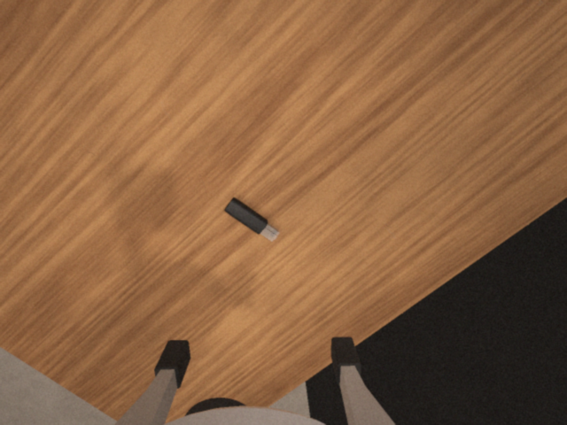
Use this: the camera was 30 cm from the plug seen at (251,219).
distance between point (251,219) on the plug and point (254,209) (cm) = 1.4
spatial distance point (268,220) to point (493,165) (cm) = 23
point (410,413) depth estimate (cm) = 60.7
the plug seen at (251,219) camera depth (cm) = 30
